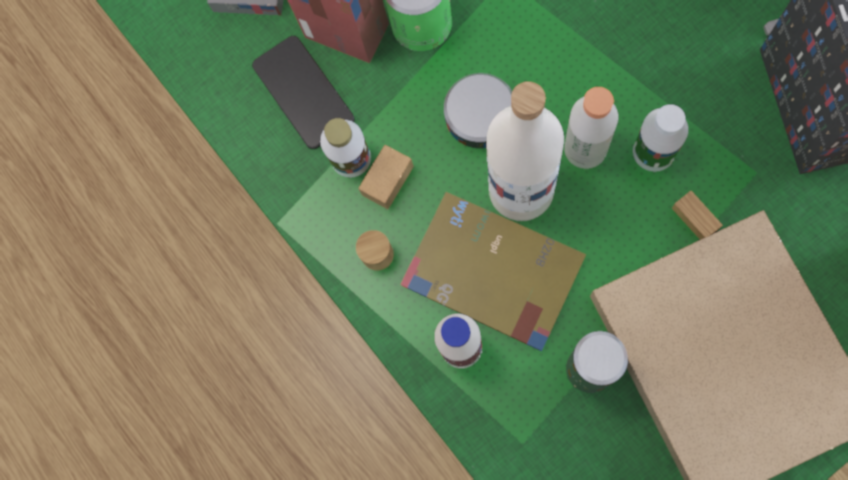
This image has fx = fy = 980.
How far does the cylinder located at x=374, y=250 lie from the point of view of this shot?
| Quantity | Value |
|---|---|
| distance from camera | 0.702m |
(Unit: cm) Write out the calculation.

Distance = 70.2 cm (given)
Answer: 70.2 cm
